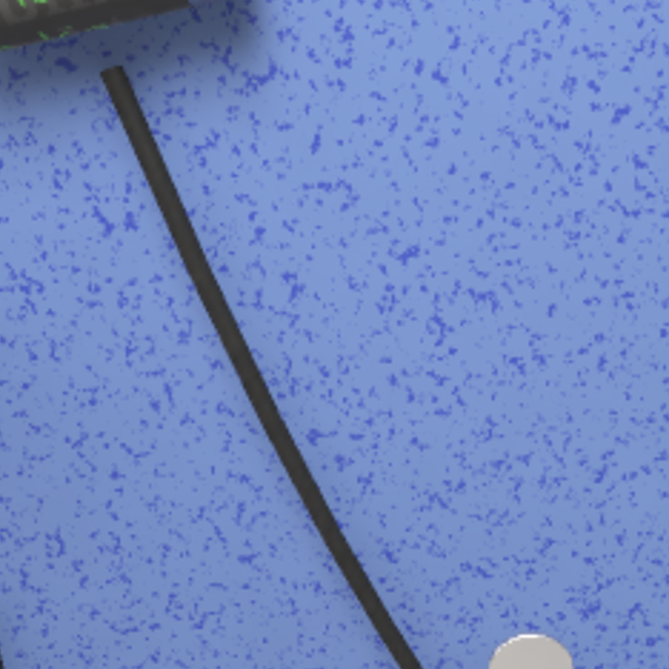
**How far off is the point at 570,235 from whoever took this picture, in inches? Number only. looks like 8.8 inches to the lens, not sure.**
6.9

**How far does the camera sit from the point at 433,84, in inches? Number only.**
6.8

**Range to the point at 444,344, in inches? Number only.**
7.2

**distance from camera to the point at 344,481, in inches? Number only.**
7.5

